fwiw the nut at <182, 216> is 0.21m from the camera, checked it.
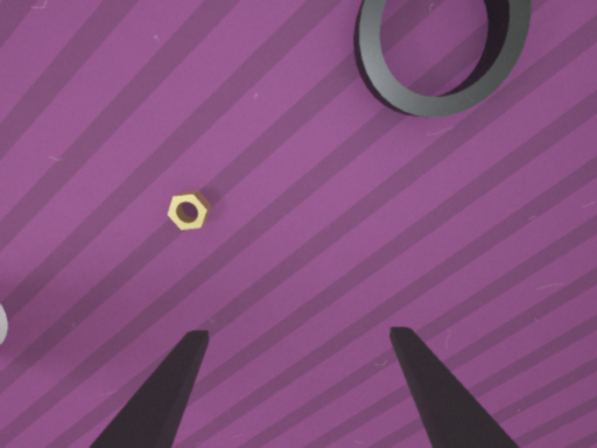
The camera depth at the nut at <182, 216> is 0.21m.
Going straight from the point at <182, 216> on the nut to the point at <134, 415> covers 0.16m.
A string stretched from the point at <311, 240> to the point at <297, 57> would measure 0.11m.
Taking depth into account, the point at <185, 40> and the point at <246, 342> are 0.2m apart.
